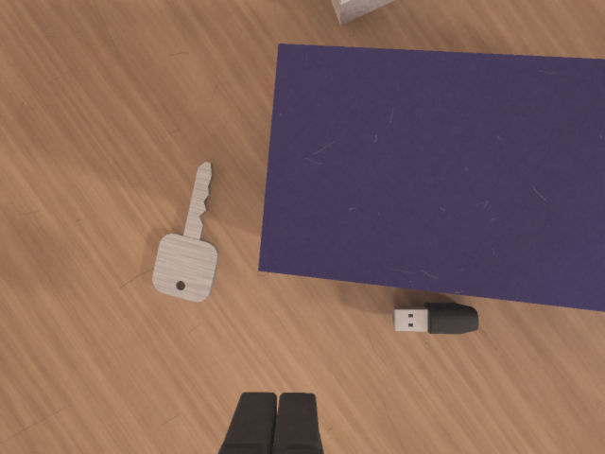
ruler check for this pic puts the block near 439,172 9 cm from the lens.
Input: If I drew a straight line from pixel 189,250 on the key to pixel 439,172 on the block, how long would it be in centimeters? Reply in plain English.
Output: Measured point to point, pixel 189,250 on the key and pixel 439,172 on the block are 10.7 cm apart.
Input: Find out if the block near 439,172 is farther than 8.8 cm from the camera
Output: yes
